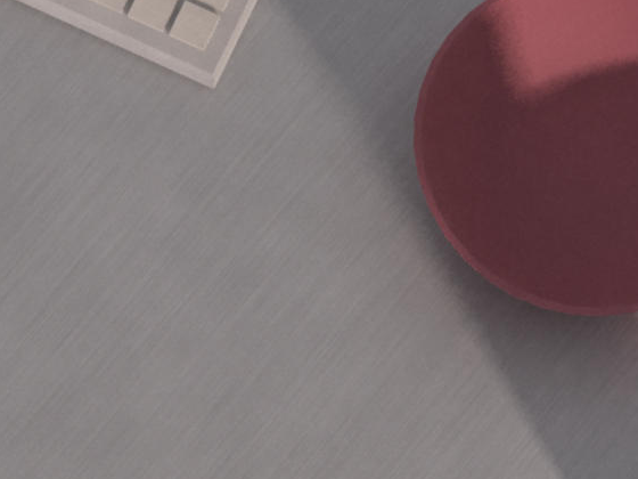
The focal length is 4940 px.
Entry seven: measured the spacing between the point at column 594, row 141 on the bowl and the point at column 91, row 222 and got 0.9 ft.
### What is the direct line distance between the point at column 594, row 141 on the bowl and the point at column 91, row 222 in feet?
0.9 ft

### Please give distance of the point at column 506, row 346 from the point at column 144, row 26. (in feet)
0.9 ft

